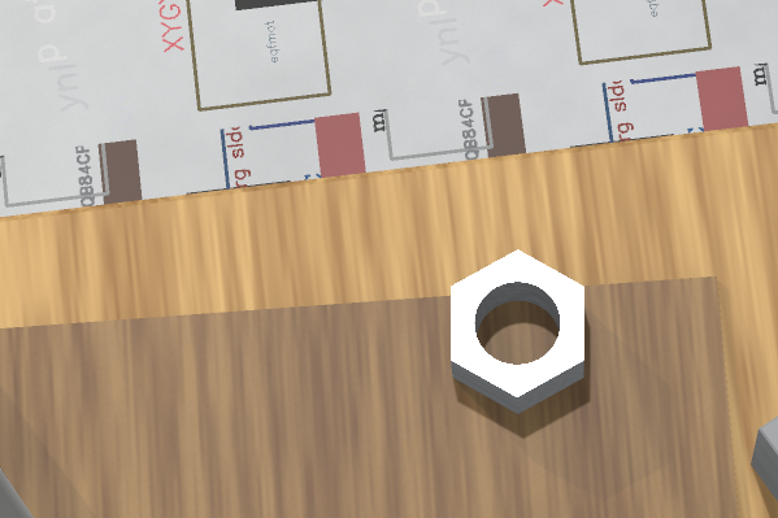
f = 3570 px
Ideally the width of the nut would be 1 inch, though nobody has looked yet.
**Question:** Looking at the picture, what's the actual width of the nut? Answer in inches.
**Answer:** 1.3 inches

